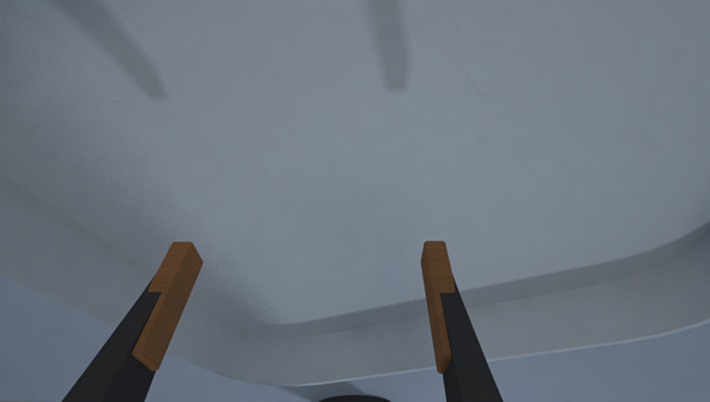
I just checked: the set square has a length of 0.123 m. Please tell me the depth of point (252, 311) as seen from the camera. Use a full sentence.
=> The range from the camera to point (252, 311) is 0.213 m.
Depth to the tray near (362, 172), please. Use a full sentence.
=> The z-distance from the camera to the tray near (362, 172) is 0.13 m.
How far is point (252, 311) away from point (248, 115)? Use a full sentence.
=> The segment joining point (252, 311) and point (248, 115) has a length of 0.145 m.
